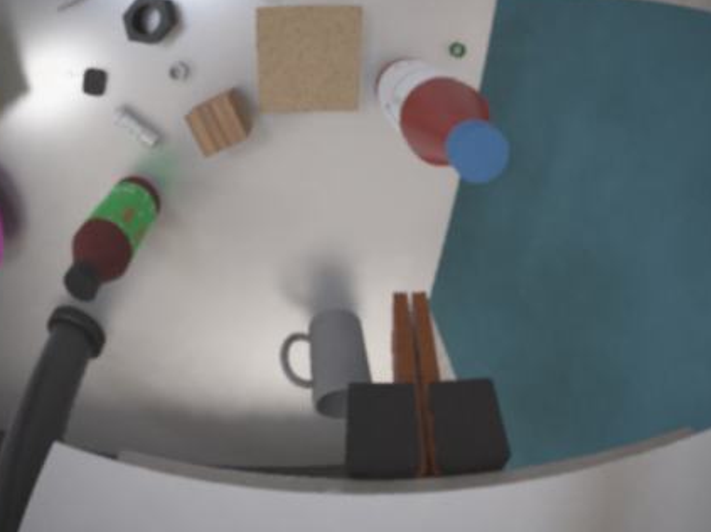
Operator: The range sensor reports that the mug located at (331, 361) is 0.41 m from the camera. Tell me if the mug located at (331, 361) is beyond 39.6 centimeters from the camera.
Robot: yes
